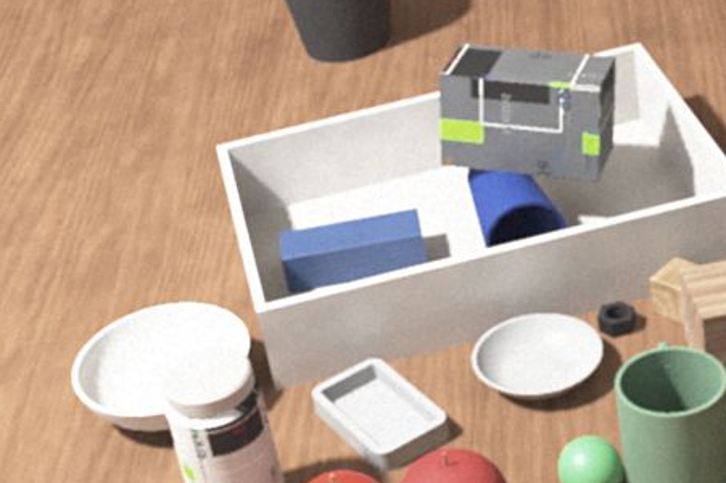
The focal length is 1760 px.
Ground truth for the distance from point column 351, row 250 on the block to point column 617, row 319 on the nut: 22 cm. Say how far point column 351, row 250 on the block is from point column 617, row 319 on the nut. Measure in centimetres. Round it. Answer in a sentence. The segment joining point column 351, row 250 on the block and point column 617, row 319 on the nut has a length of 22 cm.
